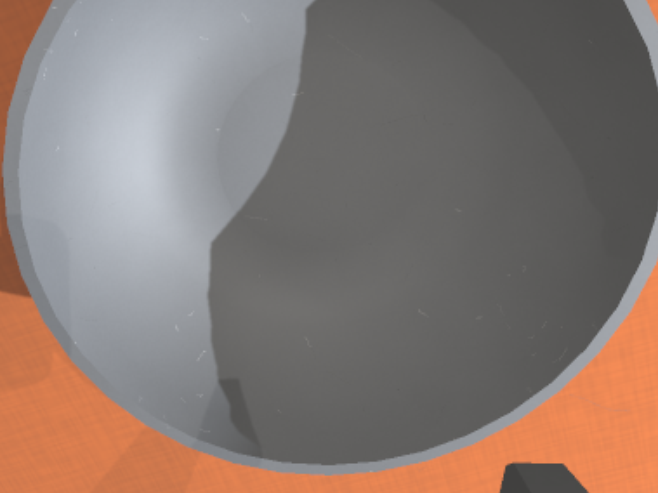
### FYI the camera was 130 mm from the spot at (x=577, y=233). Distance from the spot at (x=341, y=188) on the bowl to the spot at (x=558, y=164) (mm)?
I get 38 mm.

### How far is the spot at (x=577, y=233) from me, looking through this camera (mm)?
The camera is 130 mm from the spot at (x=577, y=233).

